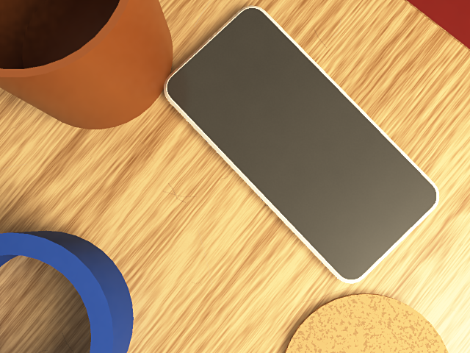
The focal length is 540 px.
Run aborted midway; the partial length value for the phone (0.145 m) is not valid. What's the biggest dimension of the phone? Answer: 0.151 m.
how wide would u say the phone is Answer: 0.073 m.
